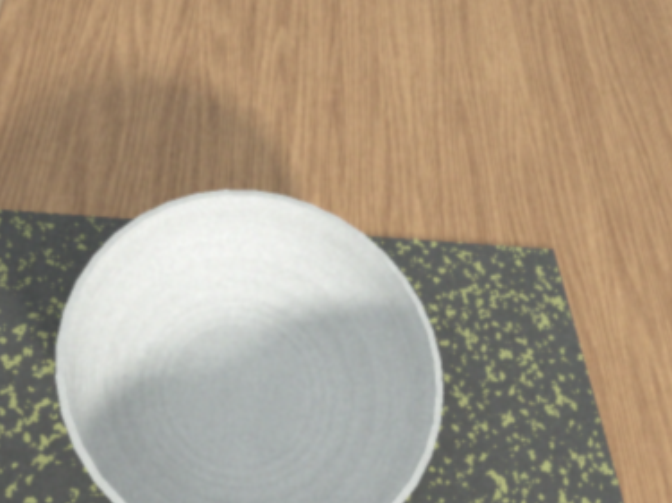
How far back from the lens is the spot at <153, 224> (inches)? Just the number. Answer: 12.8
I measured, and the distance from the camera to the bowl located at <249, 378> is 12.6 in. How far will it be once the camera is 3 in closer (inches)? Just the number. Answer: 9.6
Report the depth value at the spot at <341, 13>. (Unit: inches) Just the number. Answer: 18.1
